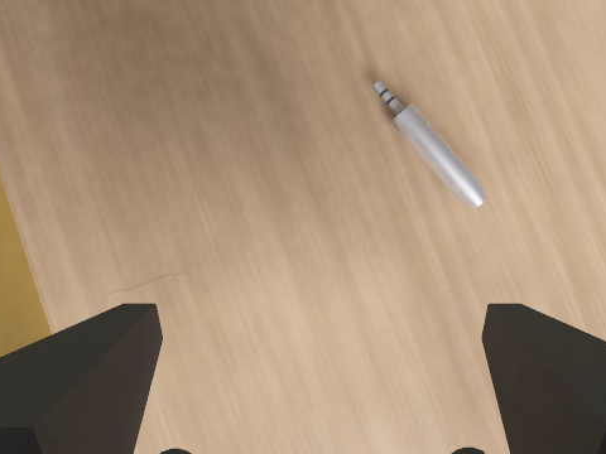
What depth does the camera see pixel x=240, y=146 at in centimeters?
16.8 cm
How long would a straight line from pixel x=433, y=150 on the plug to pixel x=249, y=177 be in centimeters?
6.2 cm
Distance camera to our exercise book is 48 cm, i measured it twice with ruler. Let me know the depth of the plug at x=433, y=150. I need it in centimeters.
16.3 cm
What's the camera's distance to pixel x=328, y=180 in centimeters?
16.8 cm
